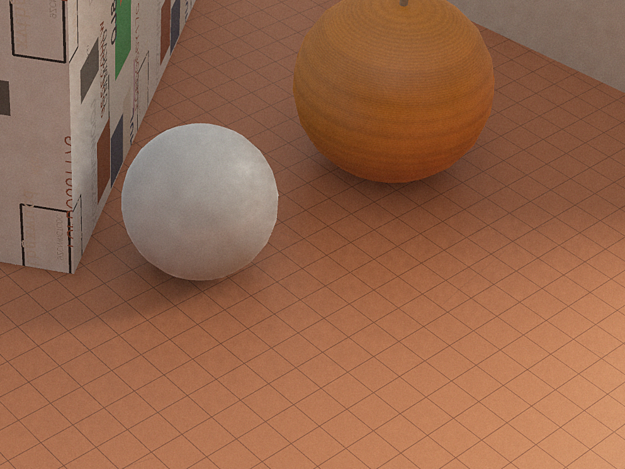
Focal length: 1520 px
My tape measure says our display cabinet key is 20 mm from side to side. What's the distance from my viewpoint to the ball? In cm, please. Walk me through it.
True size ≈ 4.2 cm
Edge pixels: (121, 202), (277, 202)
Size in pixels = 277 − 121 = 156 px
Depth = focal length × true size ÷ size in pixels = 1520 × 4.2 ÷ 156 = 40.9 cm
